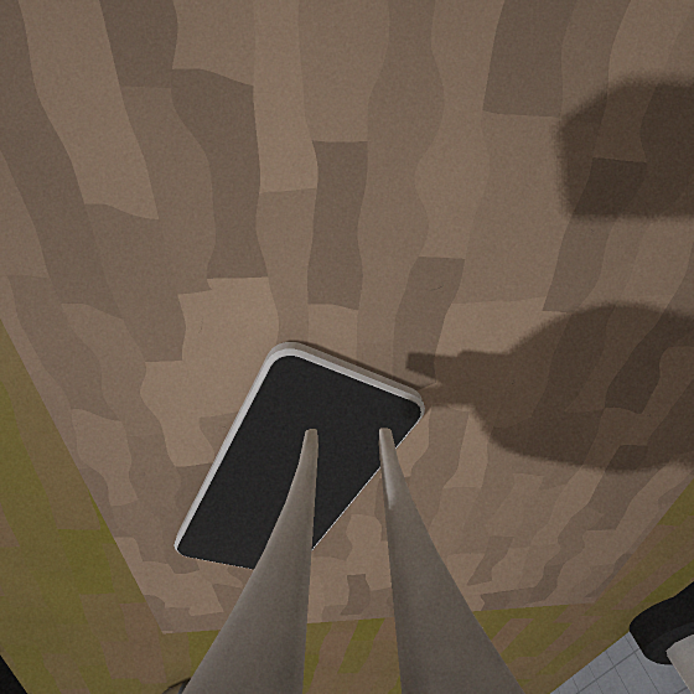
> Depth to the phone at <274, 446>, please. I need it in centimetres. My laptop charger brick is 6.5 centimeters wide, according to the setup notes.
16.1
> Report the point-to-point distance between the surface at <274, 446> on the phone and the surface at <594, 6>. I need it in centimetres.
17.5
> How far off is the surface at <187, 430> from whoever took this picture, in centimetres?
16.3
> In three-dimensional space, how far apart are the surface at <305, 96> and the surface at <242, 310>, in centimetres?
7
